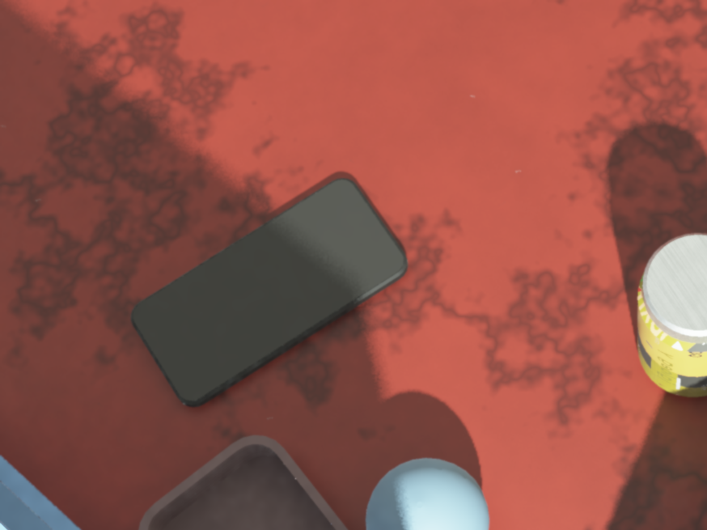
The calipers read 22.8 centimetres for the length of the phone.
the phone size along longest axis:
22.8 centimetres
